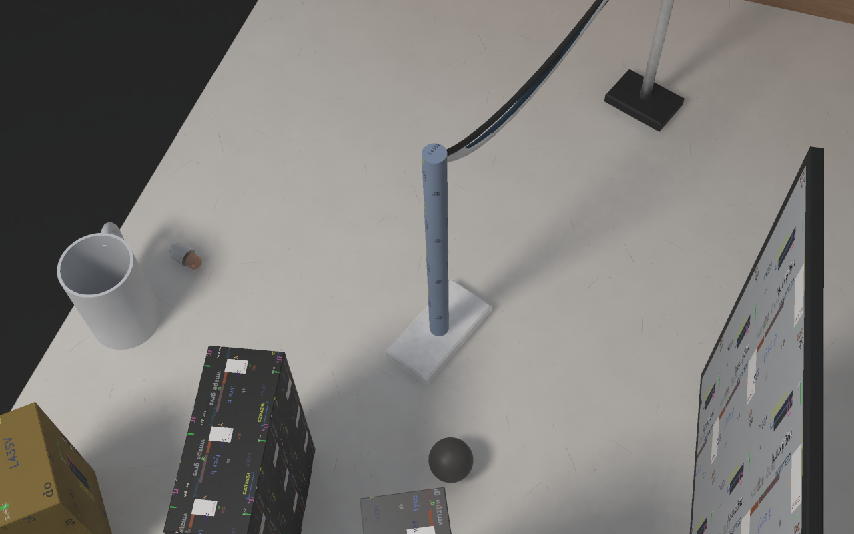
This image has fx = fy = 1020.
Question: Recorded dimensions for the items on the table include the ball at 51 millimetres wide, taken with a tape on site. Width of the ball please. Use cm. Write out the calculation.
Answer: True span = 5.1 cm (as stated)
No estimate is needed, so the answer is 5.1 cm.
